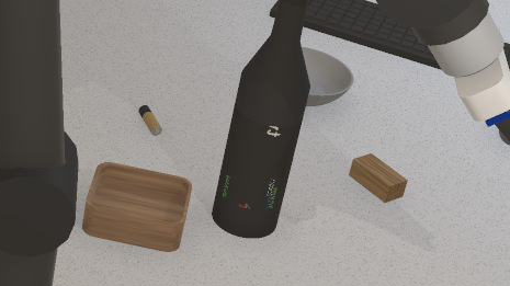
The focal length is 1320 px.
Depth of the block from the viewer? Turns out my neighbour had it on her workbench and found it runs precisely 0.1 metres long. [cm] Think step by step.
Physical span = 10.0 cm (as stated)
Edges: (353, 159), (401, 195)
Apparent span = sqrt((401 - 353)**2 + (195 - 159)**2) = 60 px
Distance = focal length * physical span / apparent span = 1320 * 10.0 / 60 = 220.0 cm
